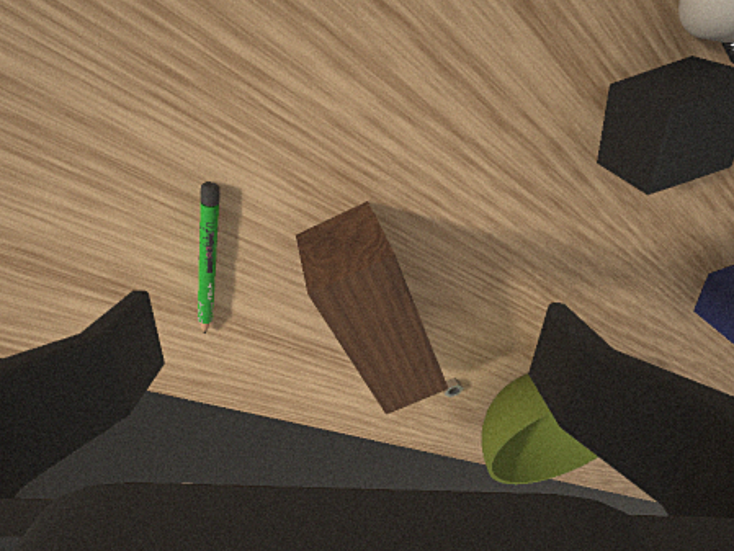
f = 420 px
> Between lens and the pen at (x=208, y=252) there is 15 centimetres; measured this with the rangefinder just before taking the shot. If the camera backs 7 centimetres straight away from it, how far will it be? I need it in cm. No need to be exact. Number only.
22
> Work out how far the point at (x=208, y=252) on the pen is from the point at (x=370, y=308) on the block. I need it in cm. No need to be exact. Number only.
6
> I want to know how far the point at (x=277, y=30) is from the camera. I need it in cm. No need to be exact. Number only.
12
